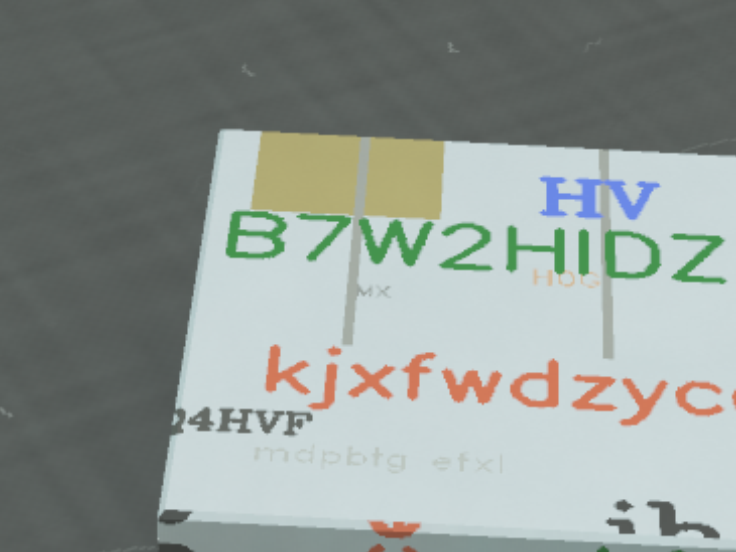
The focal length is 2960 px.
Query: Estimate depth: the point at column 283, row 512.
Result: approx. 0.343m
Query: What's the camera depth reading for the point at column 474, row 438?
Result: approx. 0.354m
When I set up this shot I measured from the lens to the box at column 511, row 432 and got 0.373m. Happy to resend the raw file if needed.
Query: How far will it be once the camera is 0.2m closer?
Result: 0.173m
